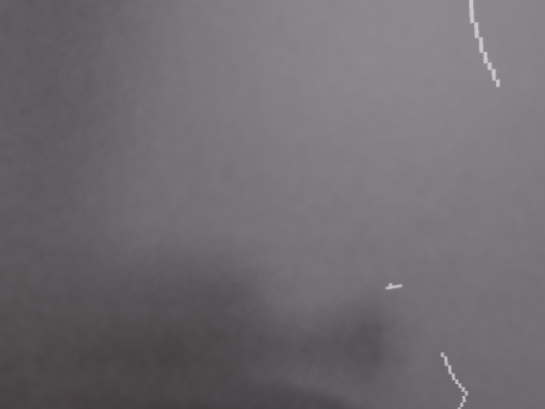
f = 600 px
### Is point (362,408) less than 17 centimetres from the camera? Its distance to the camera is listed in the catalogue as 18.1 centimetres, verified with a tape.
Nope

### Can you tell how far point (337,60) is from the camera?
13.4 centimetres

